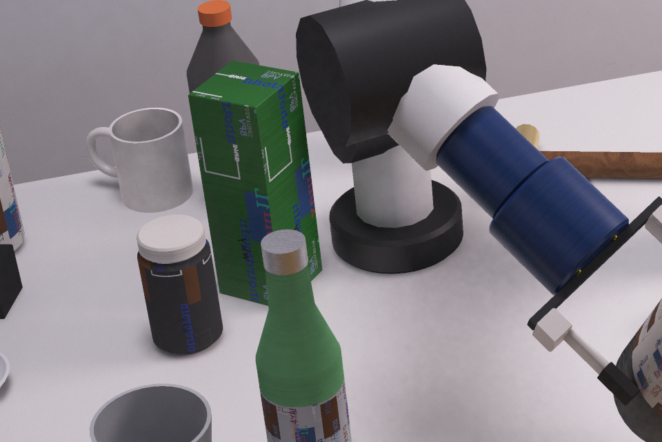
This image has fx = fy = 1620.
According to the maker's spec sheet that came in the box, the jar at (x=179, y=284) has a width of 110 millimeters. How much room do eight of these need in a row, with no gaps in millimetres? 880
